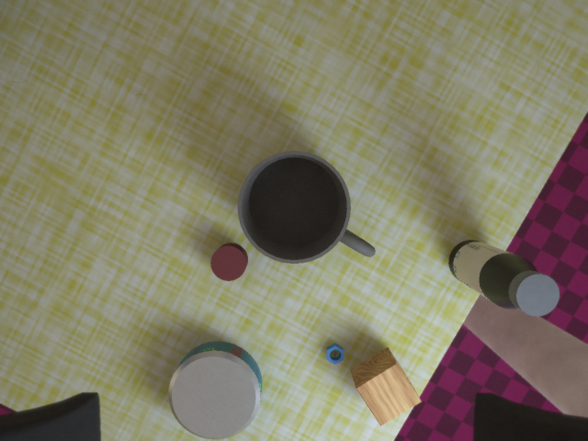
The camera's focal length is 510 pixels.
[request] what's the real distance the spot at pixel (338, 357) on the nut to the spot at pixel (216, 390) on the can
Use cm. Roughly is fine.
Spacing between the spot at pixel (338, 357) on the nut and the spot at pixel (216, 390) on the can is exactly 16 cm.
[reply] 16 cm
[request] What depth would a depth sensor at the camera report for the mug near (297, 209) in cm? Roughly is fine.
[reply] 64 cm
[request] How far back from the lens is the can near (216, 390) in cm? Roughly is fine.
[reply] 62 cm
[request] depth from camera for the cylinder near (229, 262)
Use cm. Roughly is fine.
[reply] 62 cm
